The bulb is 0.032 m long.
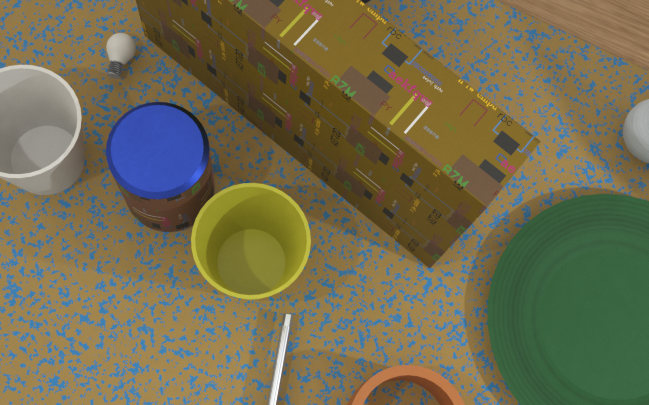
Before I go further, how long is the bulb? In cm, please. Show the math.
True size: about 3.2 cm (from the question)
There's nothing to calculate: the length is 3.2 cm.
